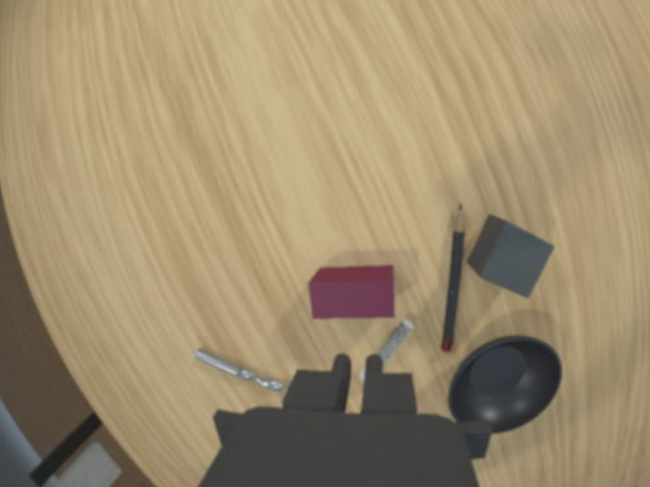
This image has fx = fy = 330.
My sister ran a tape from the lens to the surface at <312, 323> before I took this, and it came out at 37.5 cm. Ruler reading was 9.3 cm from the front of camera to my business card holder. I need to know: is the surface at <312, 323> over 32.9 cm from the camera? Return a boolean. true
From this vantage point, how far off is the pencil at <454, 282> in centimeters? about 32.1 cm
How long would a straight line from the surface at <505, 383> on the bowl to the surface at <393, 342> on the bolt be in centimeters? about 16.5 cm
